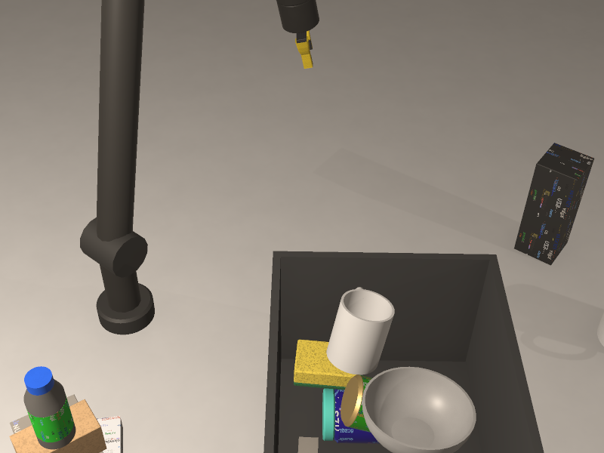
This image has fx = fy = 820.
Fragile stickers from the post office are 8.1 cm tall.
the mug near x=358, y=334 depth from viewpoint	100.6 cm
